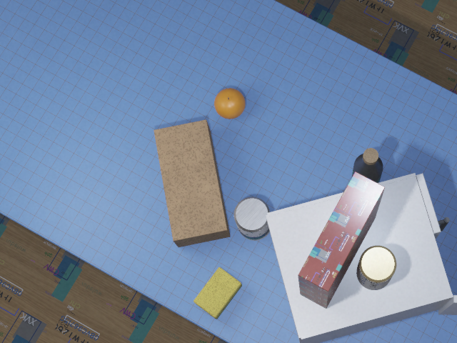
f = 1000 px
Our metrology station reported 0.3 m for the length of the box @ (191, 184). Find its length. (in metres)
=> 0.3 m end to end.
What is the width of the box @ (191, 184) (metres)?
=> 0.14 m
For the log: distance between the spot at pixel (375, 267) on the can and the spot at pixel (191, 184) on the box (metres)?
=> Straight line: 0.6 m.
